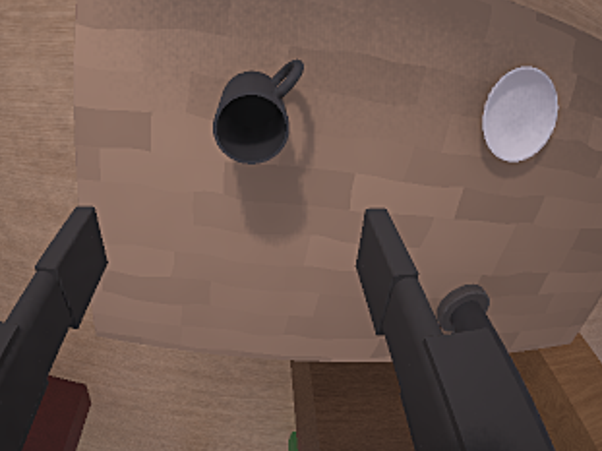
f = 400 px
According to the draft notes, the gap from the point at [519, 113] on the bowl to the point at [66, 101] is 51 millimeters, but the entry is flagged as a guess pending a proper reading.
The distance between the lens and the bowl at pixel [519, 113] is 450 millimeters.
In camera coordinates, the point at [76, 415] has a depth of 1921 millimeters.
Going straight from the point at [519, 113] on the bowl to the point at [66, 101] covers 1423 millimeters.
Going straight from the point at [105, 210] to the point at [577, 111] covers 656 millimeters.
